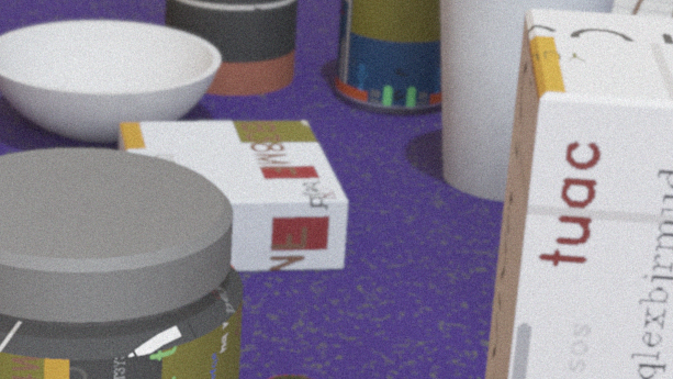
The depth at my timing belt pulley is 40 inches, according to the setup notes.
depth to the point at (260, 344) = 23 inches
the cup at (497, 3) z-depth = 26 inches
